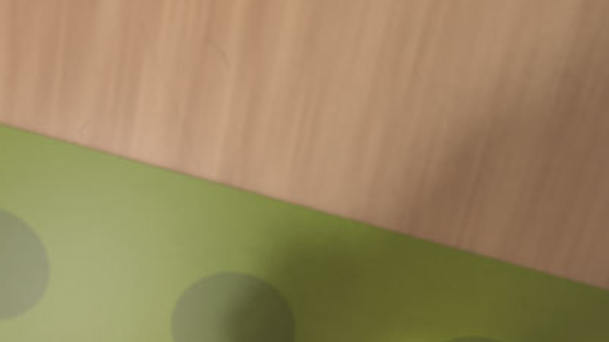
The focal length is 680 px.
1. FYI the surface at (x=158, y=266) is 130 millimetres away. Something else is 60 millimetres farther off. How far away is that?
190 millimetres
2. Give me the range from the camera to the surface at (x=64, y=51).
117 millimetres
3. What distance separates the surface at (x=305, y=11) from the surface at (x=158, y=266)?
56 millimetres
